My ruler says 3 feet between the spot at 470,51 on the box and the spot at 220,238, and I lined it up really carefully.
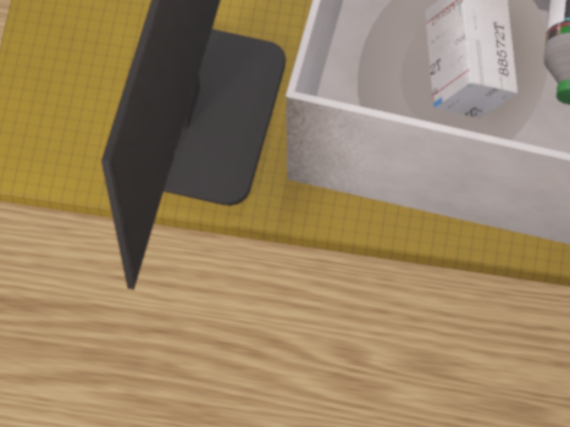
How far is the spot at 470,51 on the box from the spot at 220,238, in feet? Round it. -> 3 feet, as you mentioned.
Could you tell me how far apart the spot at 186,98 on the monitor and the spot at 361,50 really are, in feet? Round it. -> It comes to 1 foot.
